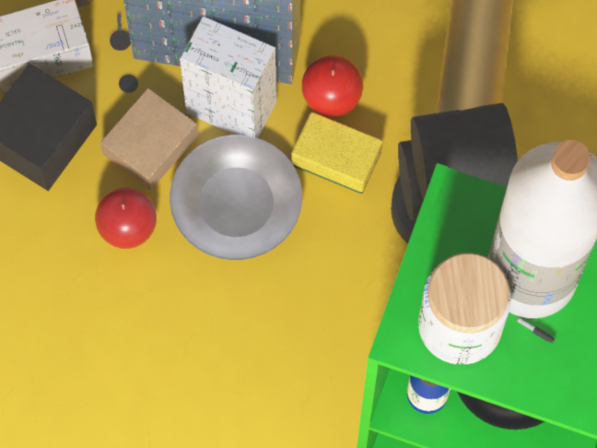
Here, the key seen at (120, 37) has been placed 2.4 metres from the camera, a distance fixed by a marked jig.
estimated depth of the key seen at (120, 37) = 2.4 metres
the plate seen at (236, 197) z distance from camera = 2.34 metres
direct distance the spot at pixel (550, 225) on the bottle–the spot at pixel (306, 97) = 0.77 metres
